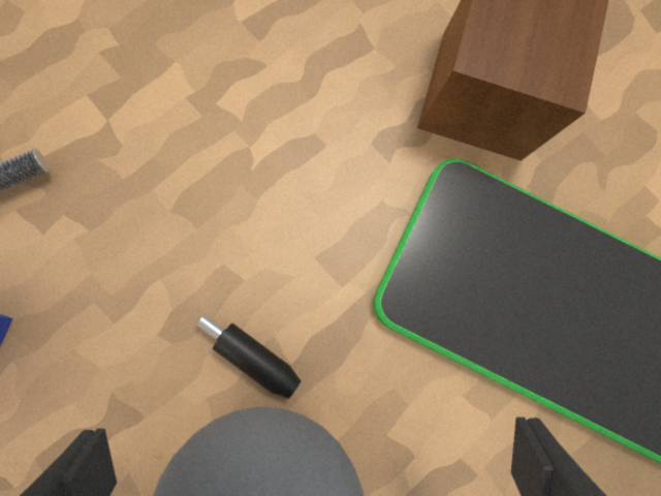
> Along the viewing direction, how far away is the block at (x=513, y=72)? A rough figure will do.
around 17 cm
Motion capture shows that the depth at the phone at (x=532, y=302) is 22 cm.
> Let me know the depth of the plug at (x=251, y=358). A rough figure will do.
around 20 cm
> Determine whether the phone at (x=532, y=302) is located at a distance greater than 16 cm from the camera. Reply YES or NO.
YES
